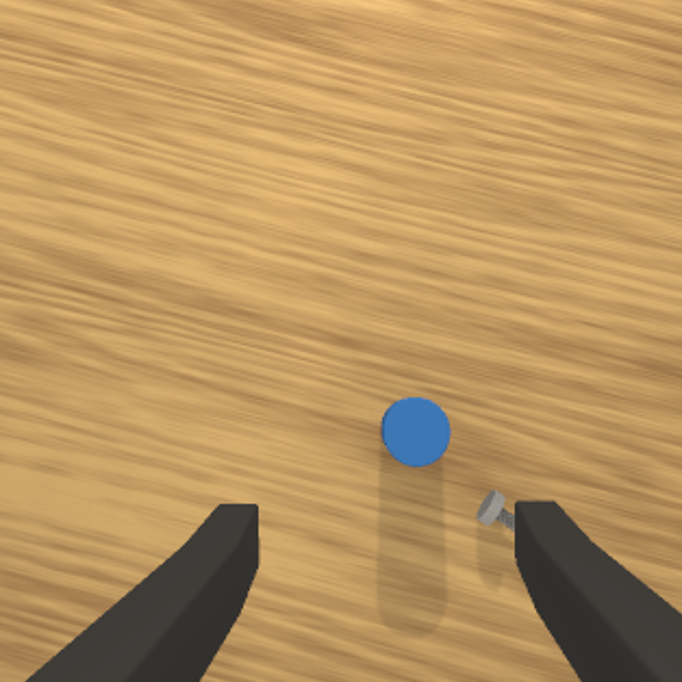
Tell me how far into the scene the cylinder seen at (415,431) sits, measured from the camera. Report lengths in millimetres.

262 mm.

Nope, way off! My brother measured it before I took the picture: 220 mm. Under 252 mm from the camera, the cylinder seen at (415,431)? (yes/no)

Yes.

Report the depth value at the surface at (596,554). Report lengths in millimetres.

107 mm.

